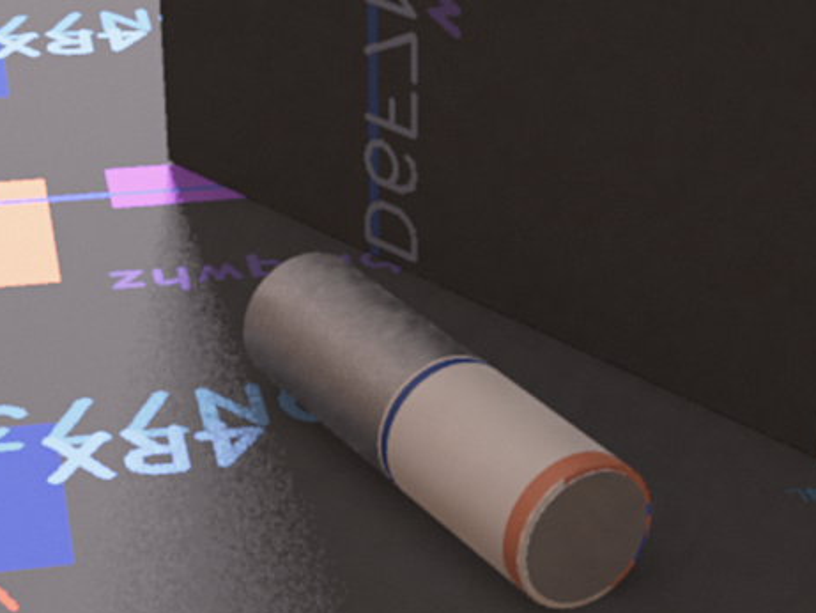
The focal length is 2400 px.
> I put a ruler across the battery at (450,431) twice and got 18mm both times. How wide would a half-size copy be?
9mm
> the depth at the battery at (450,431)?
approximately 284mm
